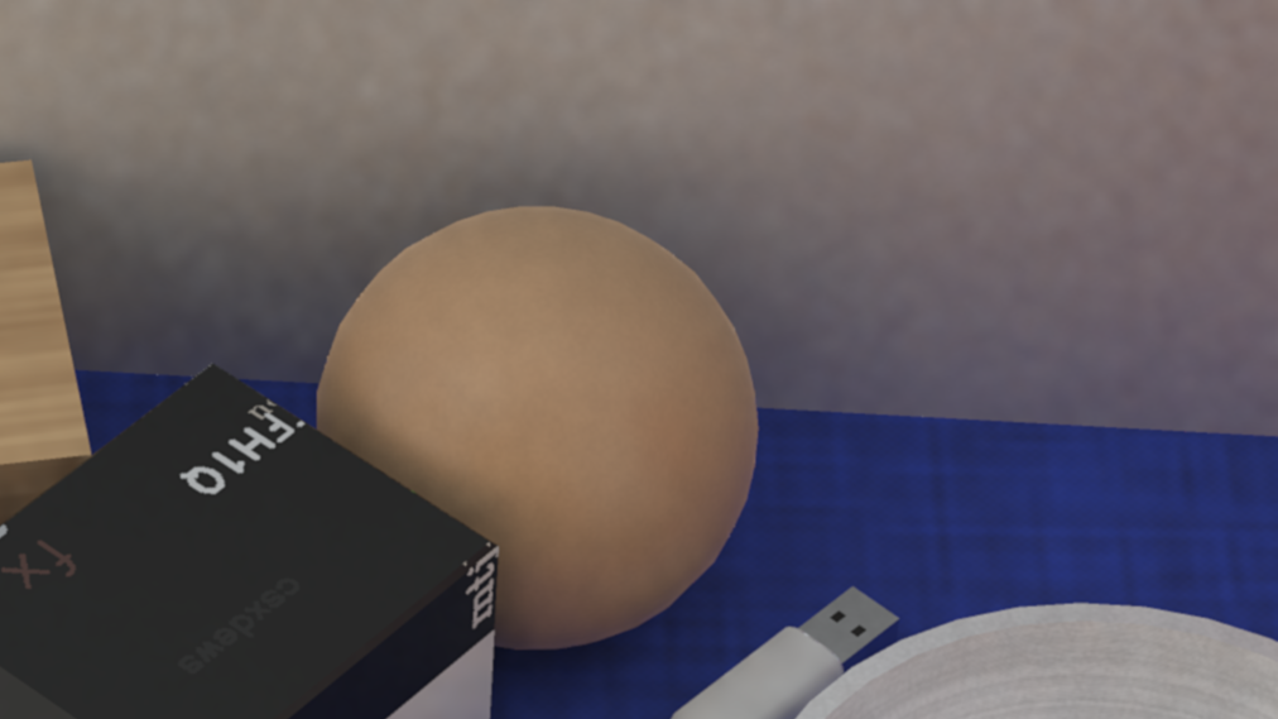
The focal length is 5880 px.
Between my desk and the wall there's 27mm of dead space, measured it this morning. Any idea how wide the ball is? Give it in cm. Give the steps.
Distance ≈ 74.5 cm
Edge pixels: (416, 242), (695, 581)
Apparent span = √((695 − 416)² + (581 − 242)²) = 439 px
Actual span = distance × apparent span / focal length = 74.5 × 439 / 5880 = 5.6 cm
